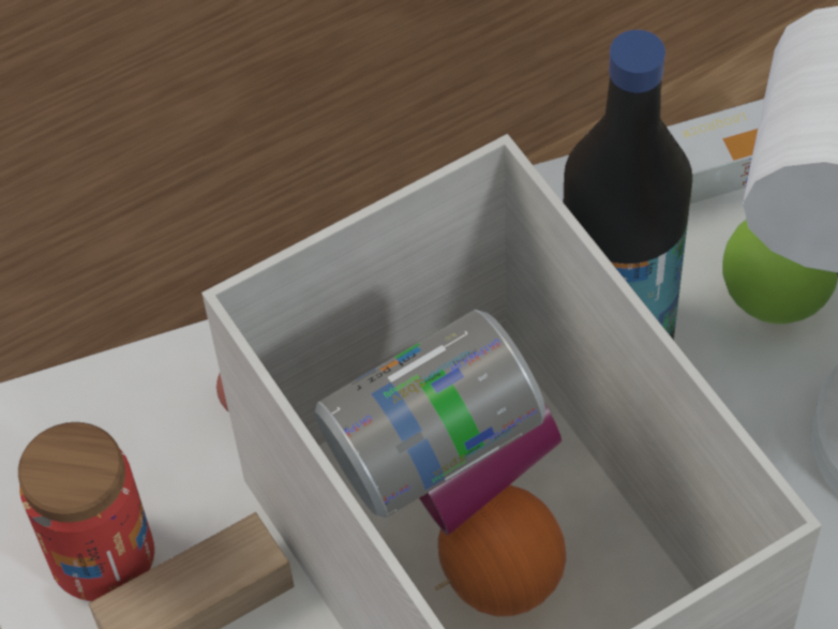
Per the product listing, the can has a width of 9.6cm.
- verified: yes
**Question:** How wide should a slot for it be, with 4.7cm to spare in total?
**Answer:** 14.3cm

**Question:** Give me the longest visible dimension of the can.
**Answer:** 15.4cm

